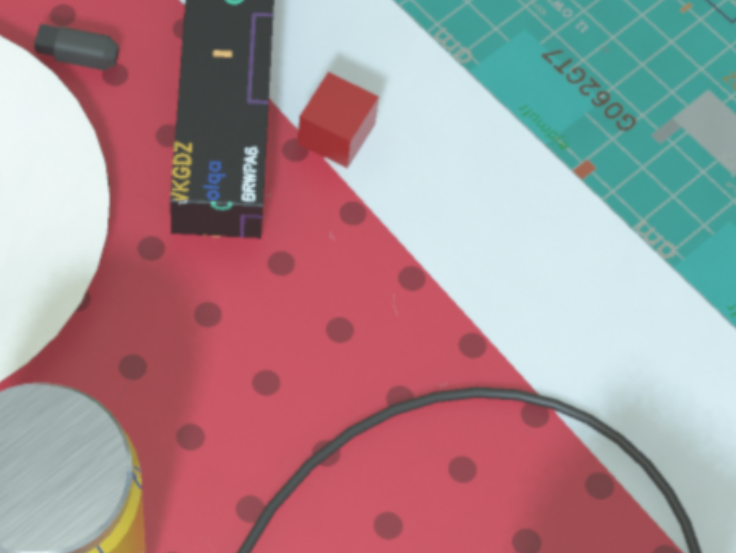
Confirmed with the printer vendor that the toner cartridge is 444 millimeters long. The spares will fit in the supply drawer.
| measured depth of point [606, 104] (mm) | 2295 |
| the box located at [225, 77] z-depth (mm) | 1221 |
